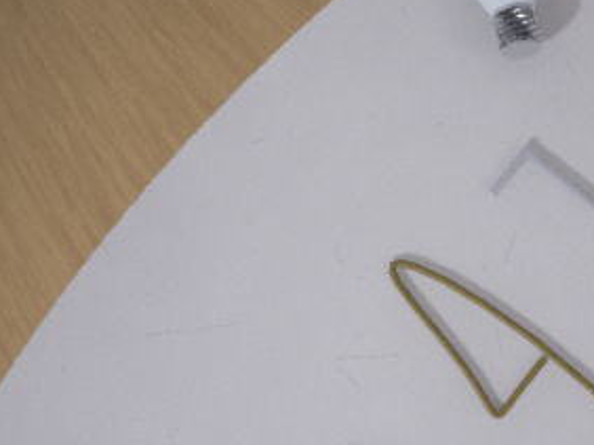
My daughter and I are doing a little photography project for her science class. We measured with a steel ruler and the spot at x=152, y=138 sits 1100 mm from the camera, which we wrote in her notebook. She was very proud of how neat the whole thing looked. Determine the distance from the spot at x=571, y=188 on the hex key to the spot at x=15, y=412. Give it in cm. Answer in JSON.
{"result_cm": 32}
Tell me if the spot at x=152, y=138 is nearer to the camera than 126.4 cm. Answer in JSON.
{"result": true}
